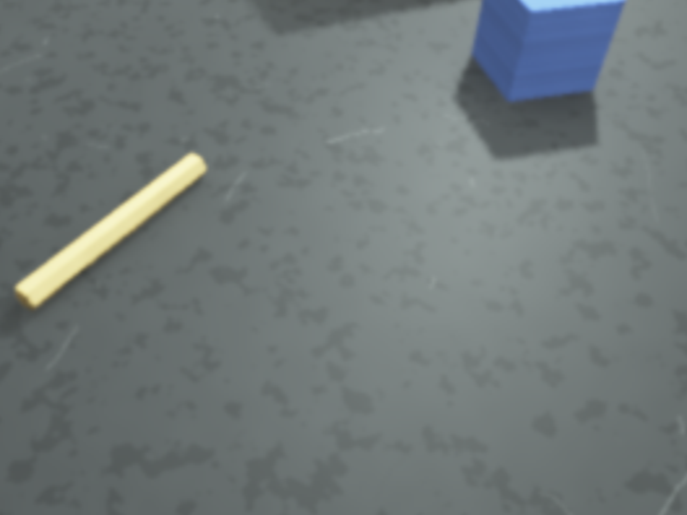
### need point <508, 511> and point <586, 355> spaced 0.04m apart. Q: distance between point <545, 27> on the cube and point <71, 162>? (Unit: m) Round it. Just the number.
0.18

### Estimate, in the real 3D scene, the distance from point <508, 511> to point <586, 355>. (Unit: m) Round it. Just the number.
0.06

